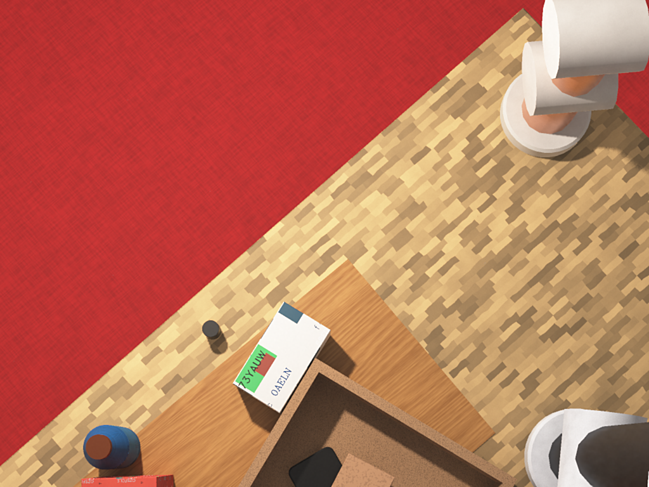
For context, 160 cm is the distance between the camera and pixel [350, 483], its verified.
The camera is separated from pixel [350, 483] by 160 cm.
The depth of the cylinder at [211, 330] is 167 cm.
